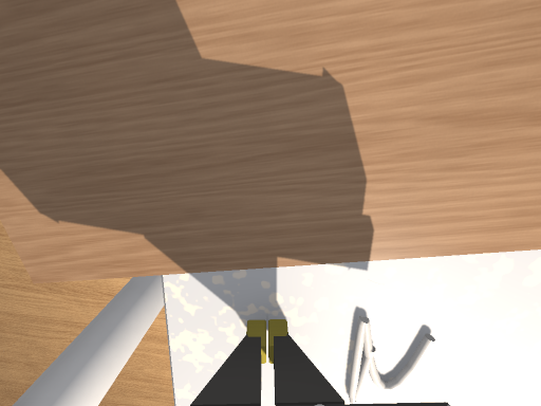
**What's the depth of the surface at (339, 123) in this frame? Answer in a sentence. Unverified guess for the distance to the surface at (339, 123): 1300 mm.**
The camera is separated from the surface at (339, 123) by 105 mm.

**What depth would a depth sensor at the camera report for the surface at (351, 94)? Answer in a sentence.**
The range from the camera to the surface at (351, 94) is 101 mm.

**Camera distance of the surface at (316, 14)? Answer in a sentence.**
In camera coordinates, the surface at (316, 14) has a depth of 93 mm.

